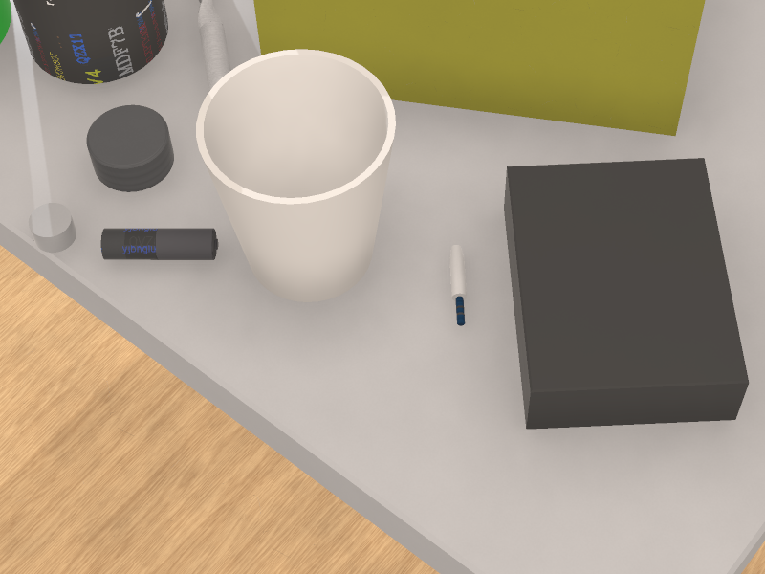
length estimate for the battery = 52 mm.
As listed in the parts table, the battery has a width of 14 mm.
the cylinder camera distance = 699 mm.
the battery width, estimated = 14 mm.
